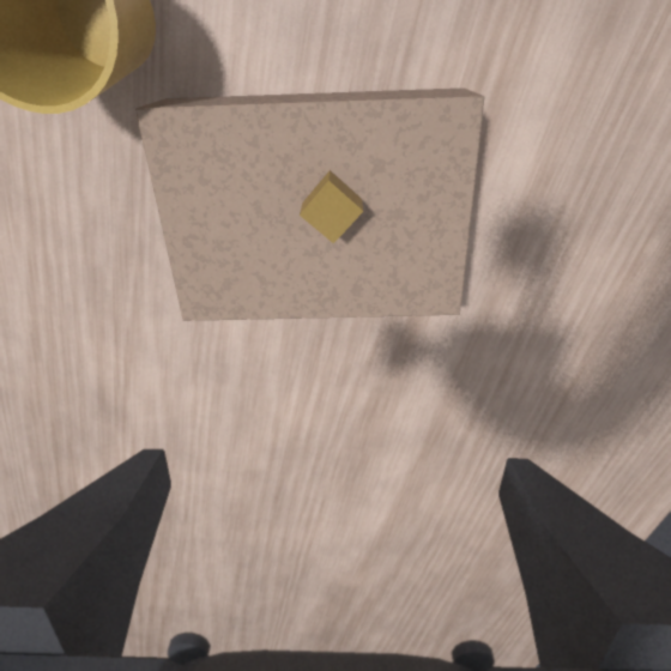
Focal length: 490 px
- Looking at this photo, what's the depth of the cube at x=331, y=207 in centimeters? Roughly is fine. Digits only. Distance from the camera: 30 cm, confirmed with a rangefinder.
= 30
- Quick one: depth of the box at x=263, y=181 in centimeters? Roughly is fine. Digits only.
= 32
